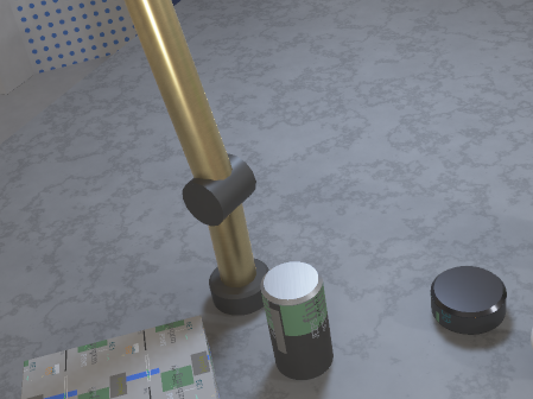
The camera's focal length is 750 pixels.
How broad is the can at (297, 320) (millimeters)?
63 mm.
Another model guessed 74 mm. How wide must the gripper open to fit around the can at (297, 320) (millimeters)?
63 mm.
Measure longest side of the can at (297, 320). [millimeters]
132 mm.
